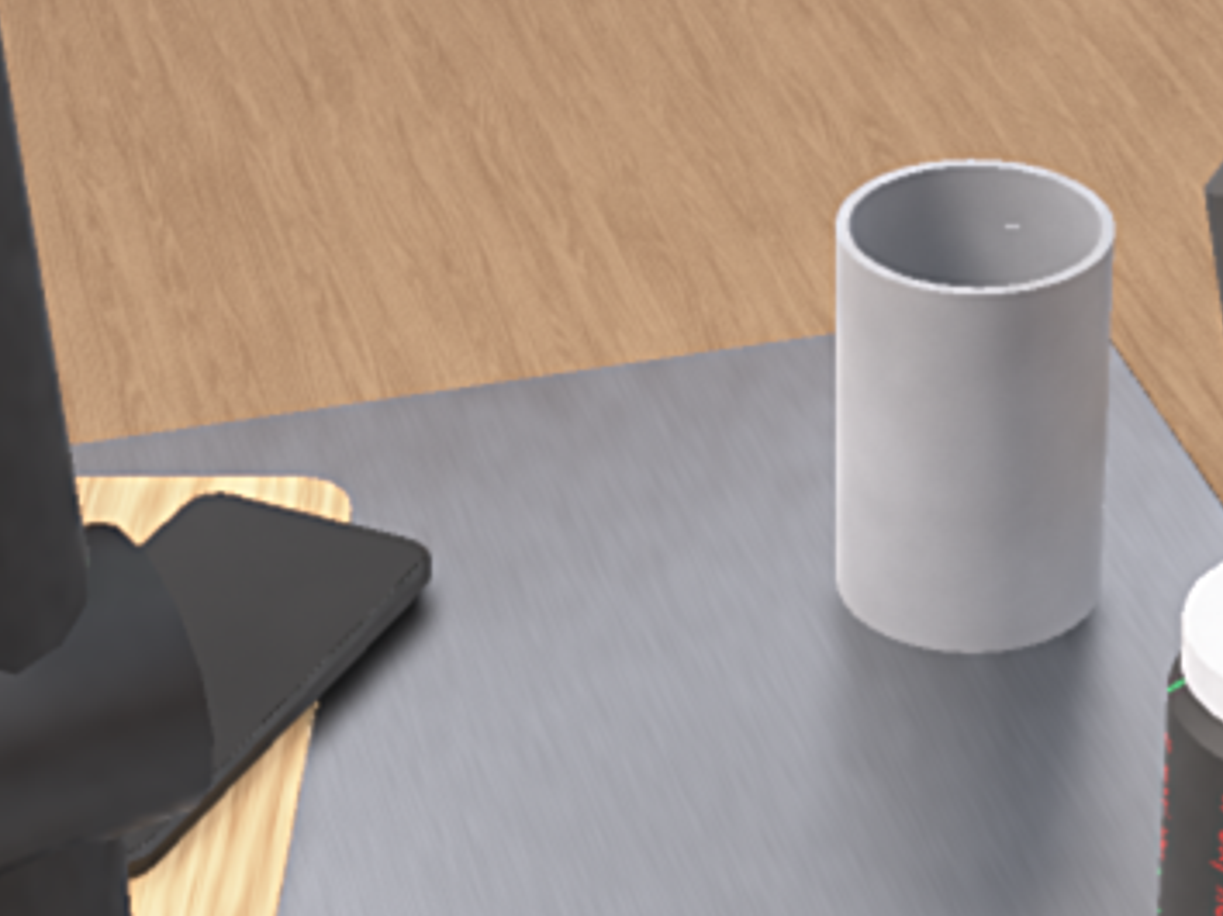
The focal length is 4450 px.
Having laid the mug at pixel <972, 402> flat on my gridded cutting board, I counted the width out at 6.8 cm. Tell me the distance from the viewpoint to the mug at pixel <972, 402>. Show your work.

True span = 6.8 cm (as stated)
Endpoints: (837, 406), (1107, 406)
Span in pixels = 1107 - 837 = 270 px
Distance from the camera = focal length · true span / span in pixels = 4450 · 6.8 / 270 = 112.1 cm
